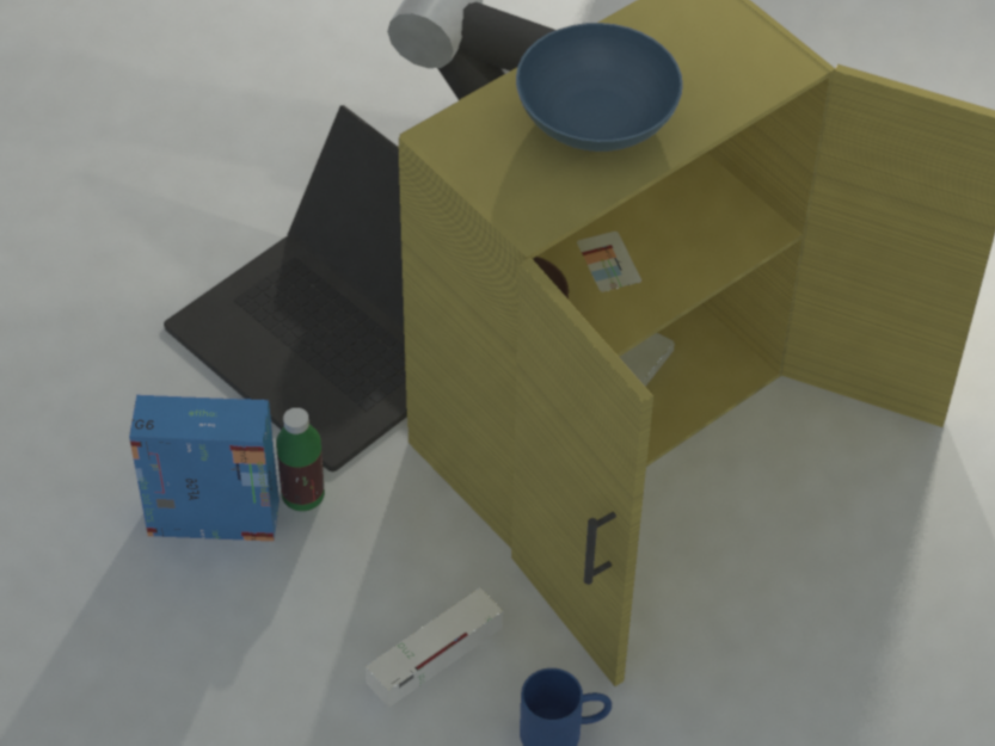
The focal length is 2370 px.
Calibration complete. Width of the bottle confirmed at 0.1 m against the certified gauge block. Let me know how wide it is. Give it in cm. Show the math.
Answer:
True span = 10.0 cm (from the question)
No estimate is needed, so the answer is 10.0 cm.
